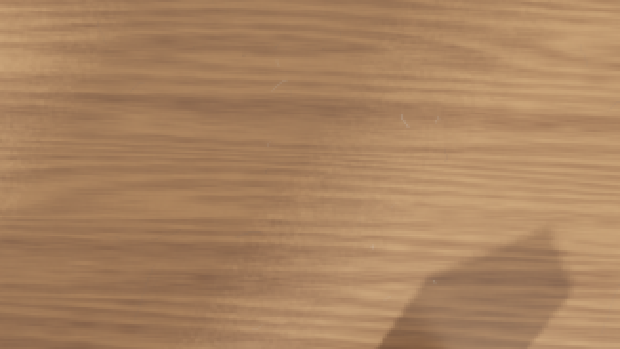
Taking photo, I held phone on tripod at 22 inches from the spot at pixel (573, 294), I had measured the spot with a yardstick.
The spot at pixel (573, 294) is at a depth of 22 inches.
